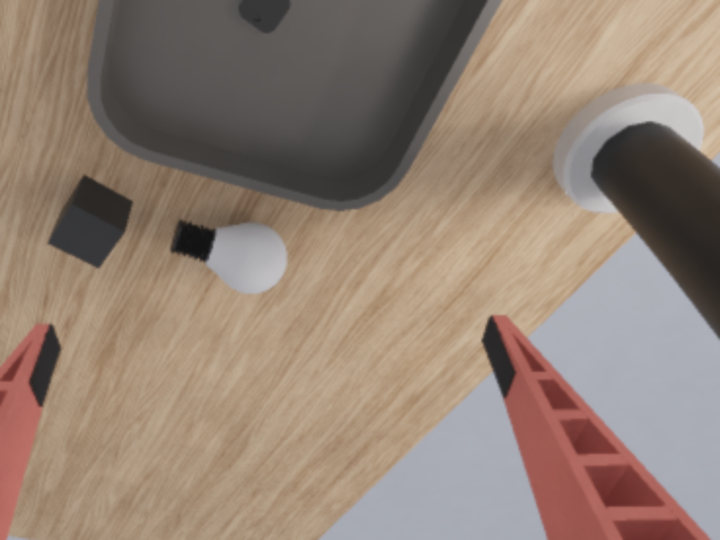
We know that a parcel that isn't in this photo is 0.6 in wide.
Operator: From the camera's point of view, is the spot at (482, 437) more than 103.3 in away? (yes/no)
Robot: No.
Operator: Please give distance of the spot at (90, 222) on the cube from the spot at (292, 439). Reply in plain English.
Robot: The straight-line distance between the spot at (90, 222) on the cube and the spot at (292, 439) is 13.2 in.
